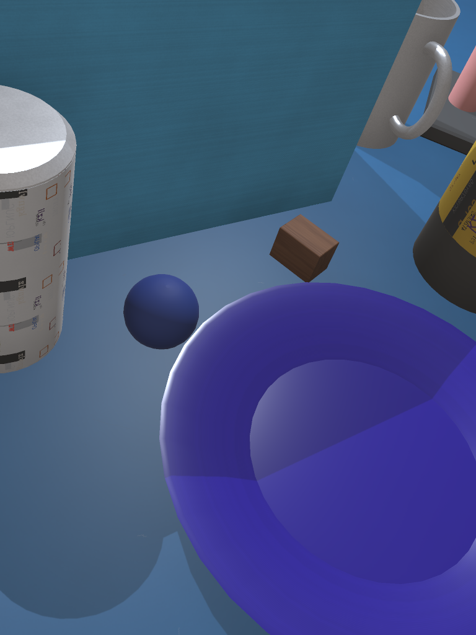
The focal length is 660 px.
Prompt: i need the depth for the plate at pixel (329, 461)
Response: About 0.335 m.

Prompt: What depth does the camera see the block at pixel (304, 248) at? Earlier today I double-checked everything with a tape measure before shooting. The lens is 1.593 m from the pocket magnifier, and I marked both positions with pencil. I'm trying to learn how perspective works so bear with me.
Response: About 0.409 m.

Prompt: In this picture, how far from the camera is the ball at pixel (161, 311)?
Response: About 0.331 m.

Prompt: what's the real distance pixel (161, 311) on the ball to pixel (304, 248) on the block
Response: About 0.118 m.

